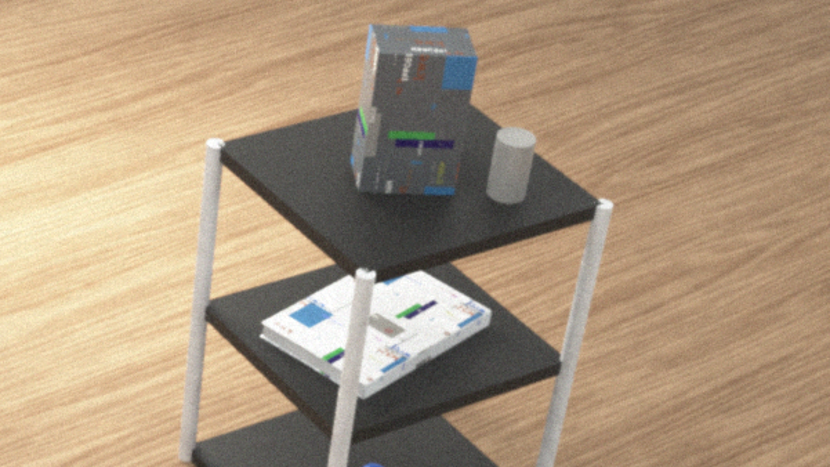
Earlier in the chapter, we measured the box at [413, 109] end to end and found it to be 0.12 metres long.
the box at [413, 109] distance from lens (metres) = 1.58
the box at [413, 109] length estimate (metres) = 0.12
